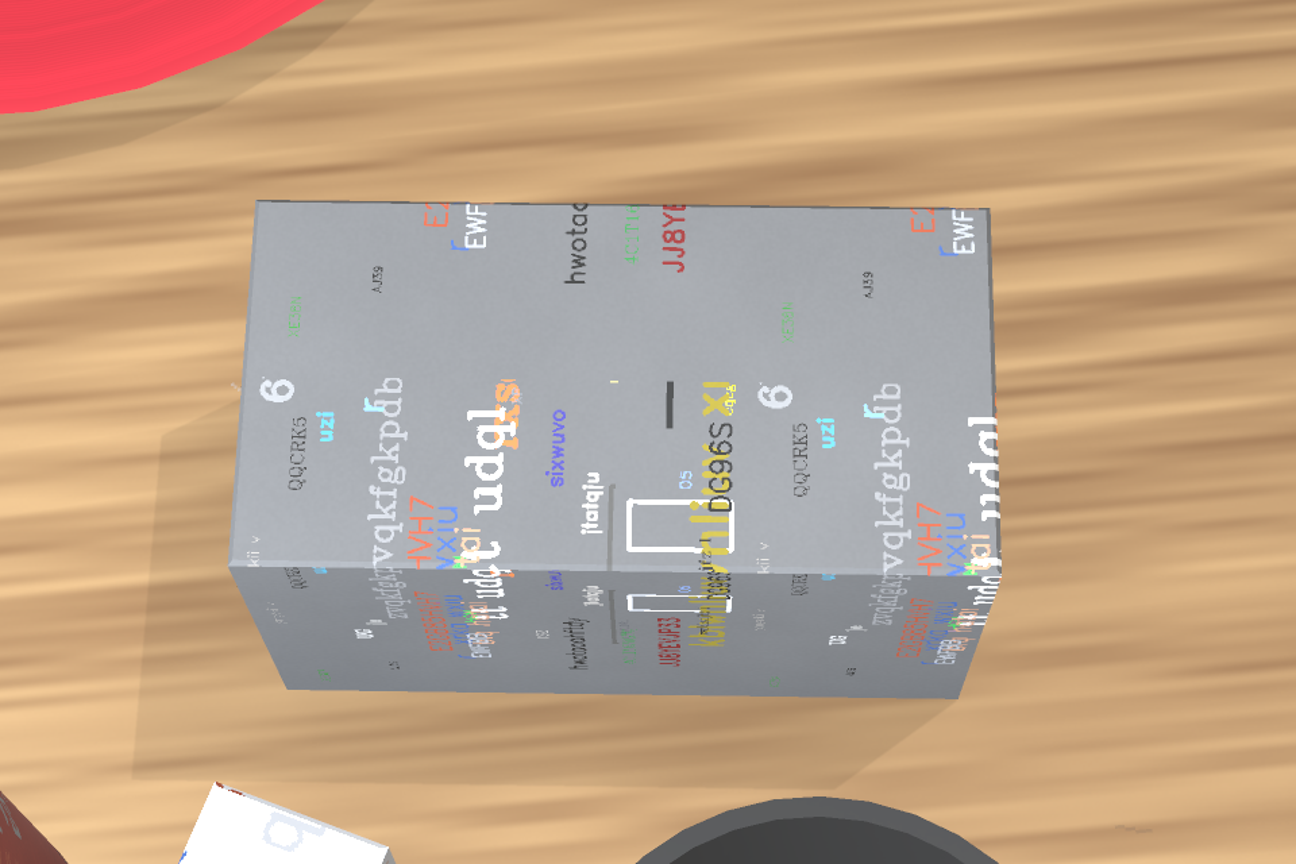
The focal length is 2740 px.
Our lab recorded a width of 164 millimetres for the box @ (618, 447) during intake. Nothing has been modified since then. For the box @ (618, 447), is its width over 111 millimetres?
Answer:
yes
